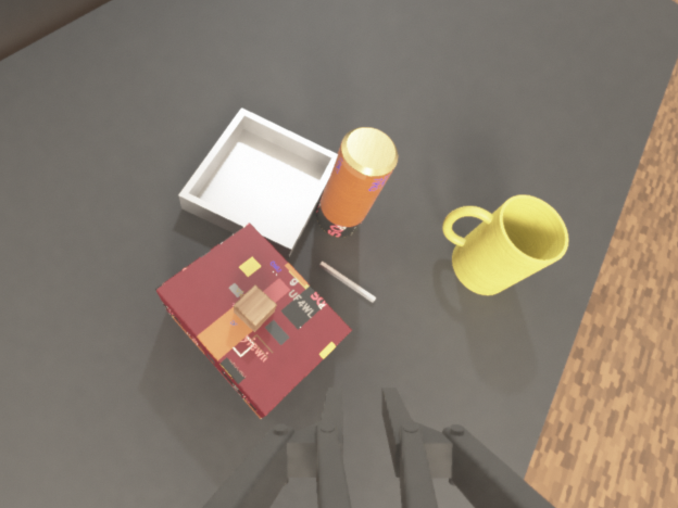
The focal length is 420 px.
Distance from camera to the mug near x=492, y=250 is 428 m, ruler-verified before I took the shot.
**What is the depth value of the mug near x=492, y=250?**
It looks closer to 428 mm, so I'd double-check that 428 m.

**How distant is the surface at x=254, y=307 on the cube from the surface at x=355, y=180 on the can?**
143 mm

